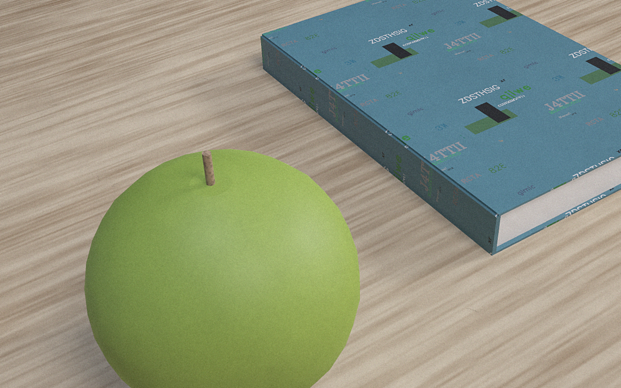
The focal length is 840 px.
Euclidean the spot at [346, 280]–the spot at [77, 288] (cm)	12
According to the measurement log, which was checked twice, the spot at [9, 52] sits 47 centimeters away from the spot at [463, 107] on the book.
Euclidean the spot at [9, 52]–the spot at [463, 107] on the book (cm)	47
